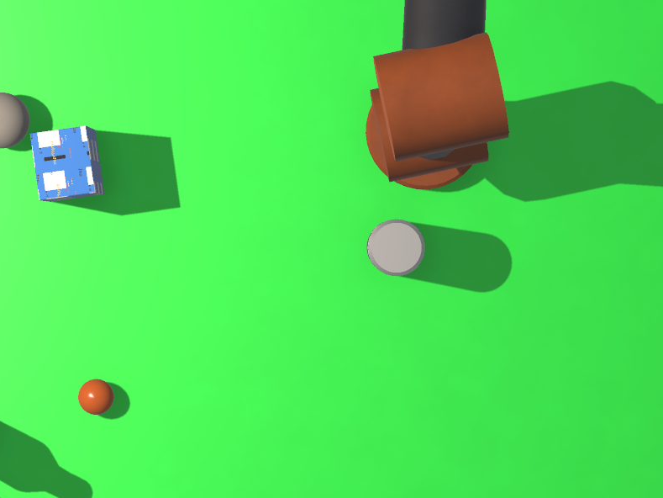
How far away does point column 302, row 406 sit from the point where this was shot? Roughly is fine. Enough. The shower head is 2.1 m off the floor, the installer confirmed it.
It's roughly 3.5 m from the lens.
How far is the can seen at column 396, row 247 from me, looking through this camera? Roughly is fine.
Looks like 3.4 m.
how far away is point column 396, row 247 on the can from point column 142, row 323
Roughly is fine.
Roughly 0.3 m.
